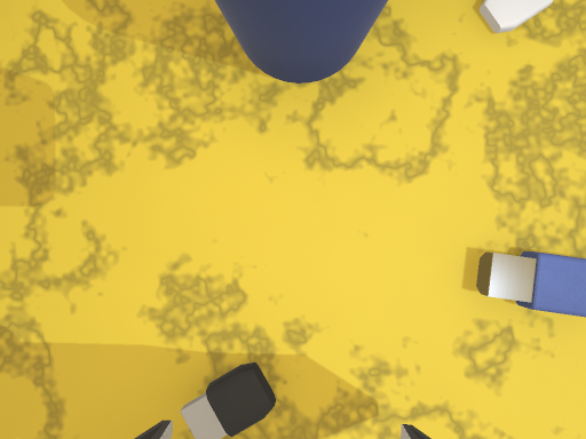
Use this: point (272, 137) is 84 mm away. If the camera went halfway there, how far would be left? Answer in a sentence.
That would be 42 mm.
